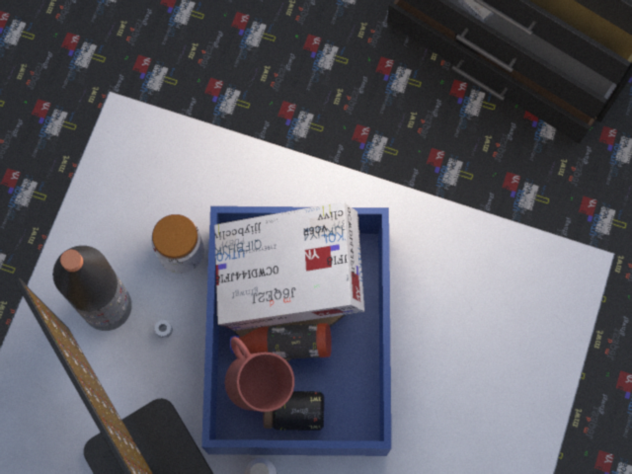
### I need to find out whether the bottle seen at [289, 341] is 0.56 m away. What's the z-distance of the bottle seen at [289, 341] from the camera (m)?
Around 1.88 m.

